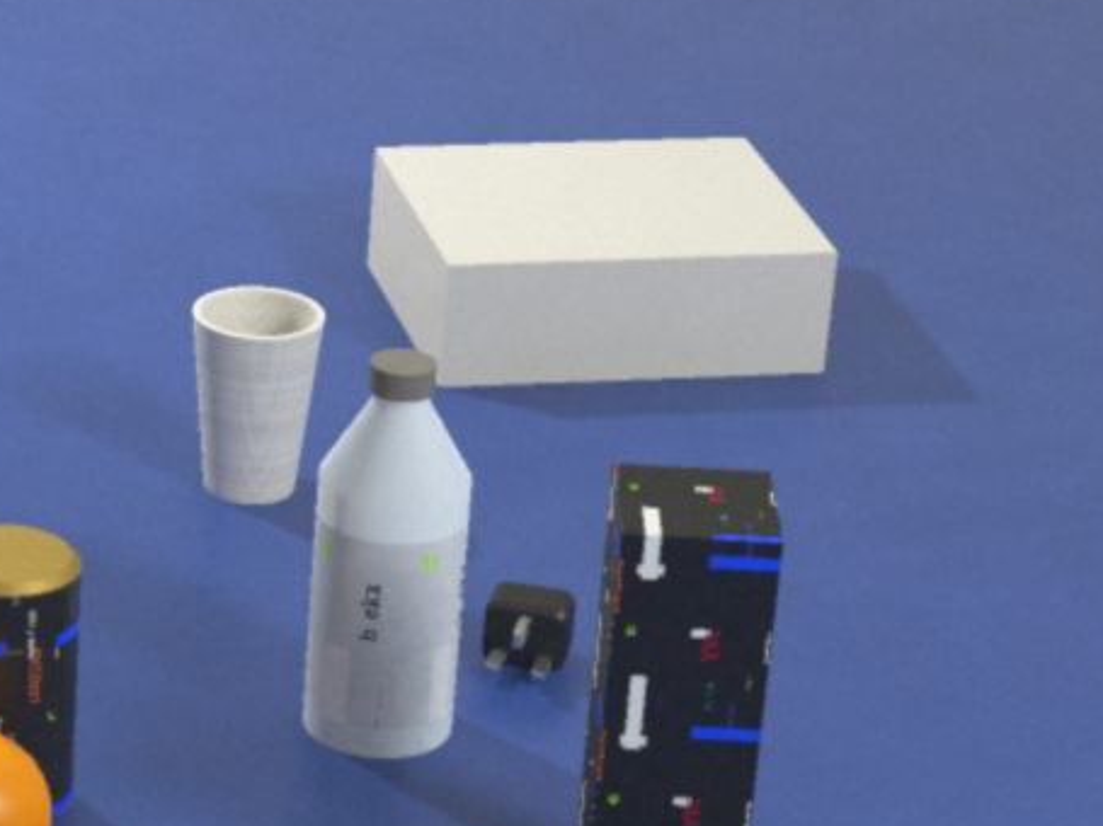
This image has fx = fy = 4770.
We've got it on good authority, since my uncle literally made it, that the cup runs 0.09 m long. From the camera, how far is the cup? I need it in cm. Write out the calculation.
Real span = 9.0 cm (from the question)
Endpoints: (259, 289), (259, 502)
Span in pixels = 502 − 289 = 213 px
Distance from the camera = focal length × real span / span in pixels = 4770 × 9.0 / 213 = 201.5 cm
